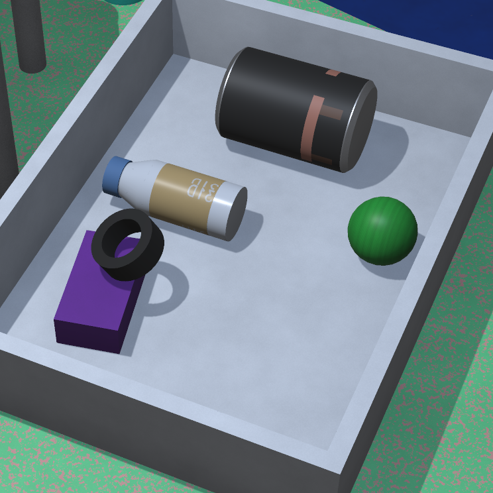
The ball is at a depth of 99.8cm.
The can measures 7.3cm across.
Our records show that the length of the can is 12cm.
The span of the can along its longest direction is 12cm.
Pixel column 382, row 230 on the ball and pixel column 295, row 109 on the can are 12.2cm apart.
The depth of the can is 103.6cm.
